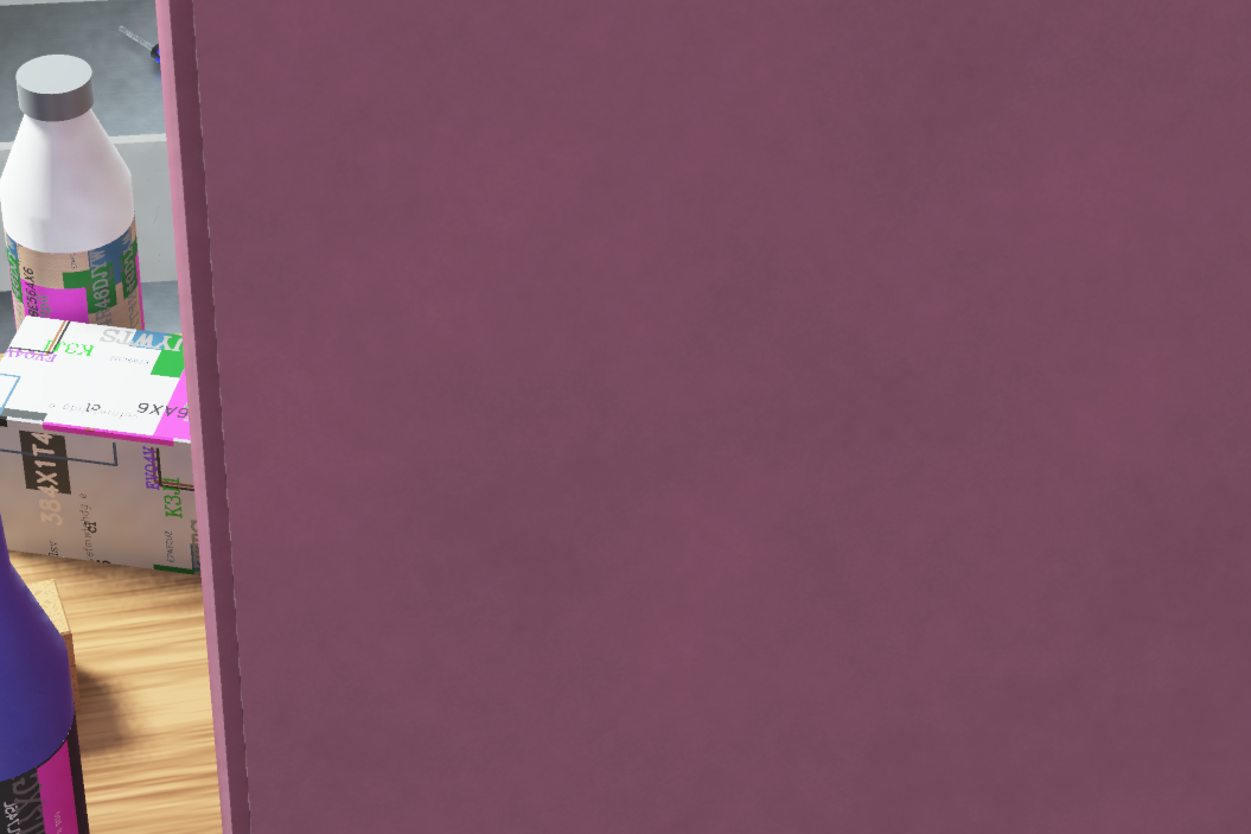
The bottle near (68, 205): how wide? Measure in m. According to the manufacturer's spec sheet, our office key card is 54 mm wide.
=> 0.052 metres
